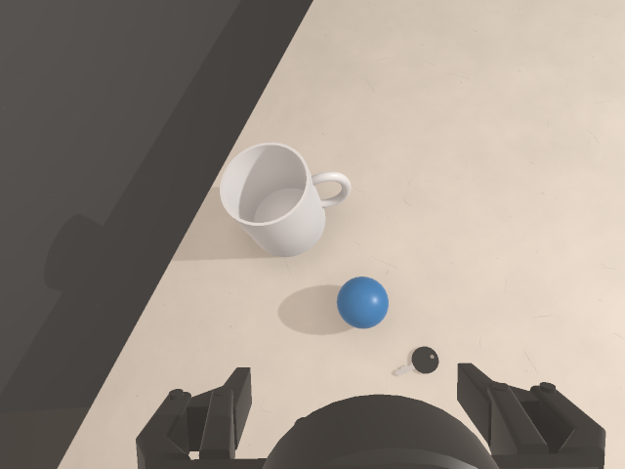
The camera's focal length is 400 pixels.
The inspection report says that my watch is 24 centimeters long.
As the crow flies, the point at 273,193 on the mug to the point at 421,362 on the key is 26 centimeters.
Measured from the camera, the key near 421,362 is 40 centimeters away.
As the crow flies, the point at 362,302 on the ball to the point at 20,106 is 52 centimeters.
